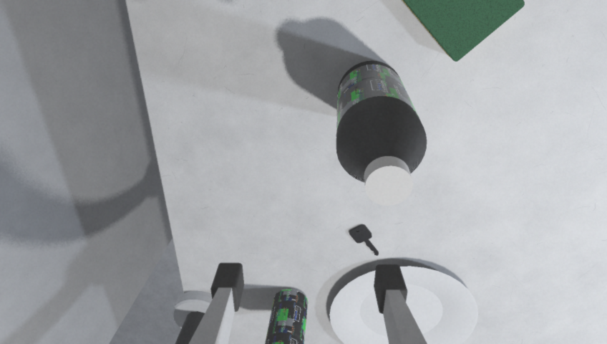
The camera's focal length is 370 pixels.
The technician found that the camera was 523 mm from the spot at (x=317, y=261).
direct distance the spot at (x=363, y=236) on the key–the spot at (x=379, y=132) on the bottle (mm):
262
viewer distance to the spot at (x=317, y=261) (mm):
523
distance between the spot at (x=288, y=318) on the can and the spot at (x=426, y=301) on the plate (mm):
206
